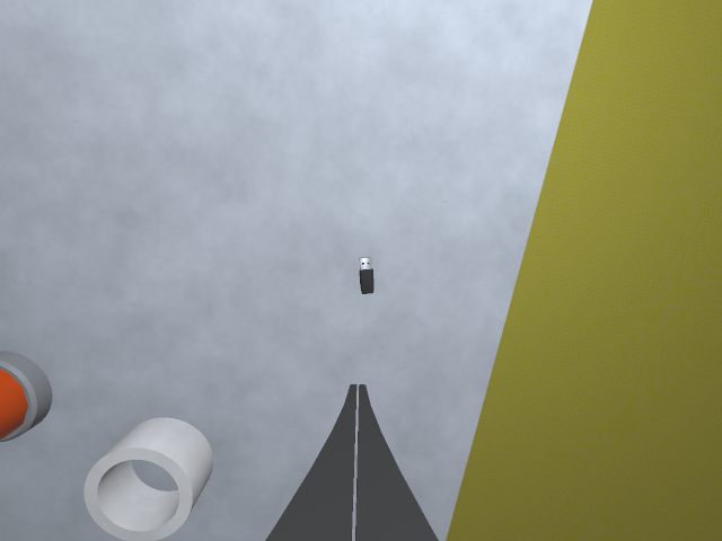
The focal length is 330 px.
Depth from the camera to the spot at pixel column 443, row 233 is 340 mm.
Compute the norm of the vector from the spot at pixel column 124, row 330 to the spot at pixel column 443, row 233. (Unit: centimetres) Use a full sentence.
The segment joining the spot at pixel column 124, row 330 and the spot at pixel column 443, row 233 has a length of 34.9 cm.

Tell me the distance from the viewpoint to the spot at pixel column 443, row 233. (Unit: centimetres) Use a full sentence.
Seen from the camera, the spot at pixel column 443, row 233 lies at a depth of 34 cm.

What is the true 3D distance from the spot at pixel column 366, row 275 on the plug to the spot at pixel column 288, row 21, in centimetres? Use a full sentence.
The direct distance between the spot at pixel column 366, row 275 on the plug and the spot at pixel column 288, row 21 works out to 25.2 cm.

